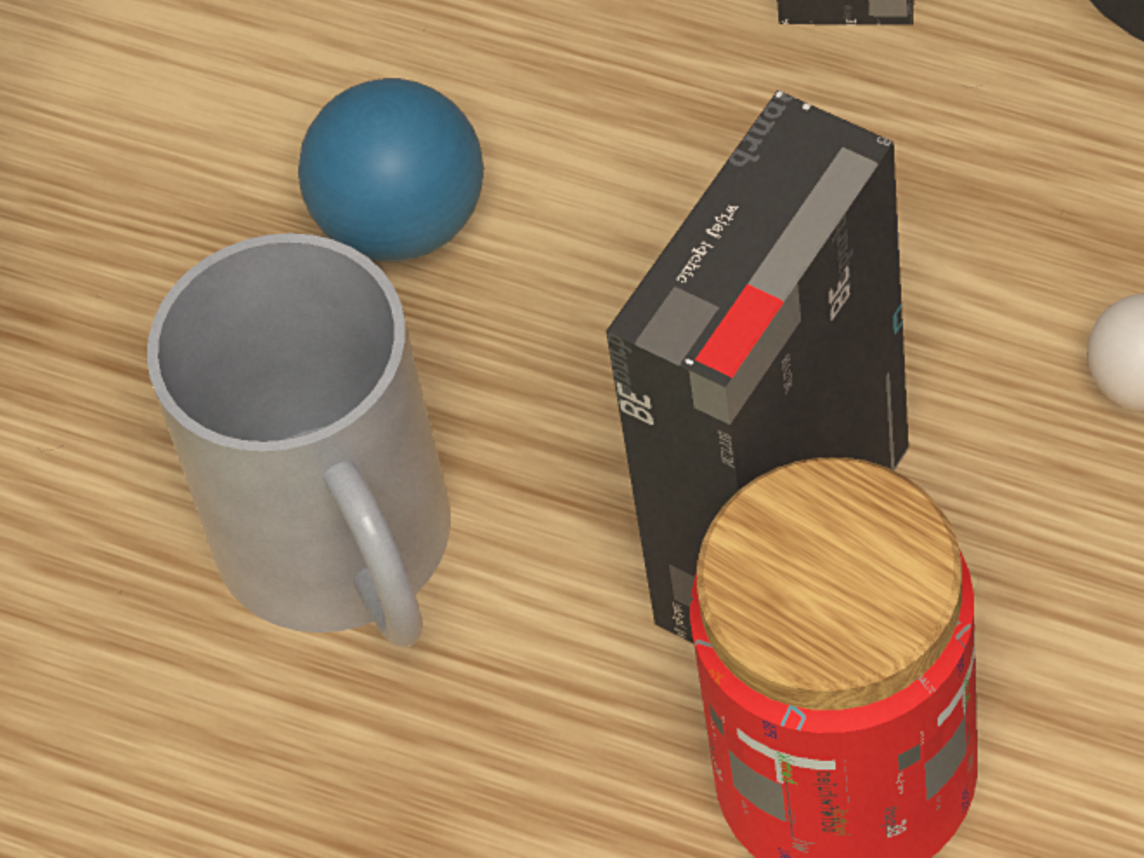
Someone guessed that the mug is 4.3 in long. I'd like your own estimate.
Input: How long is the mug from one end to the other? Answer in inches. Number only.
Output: 4.8
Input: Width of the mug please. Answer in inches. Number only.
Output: 2.7
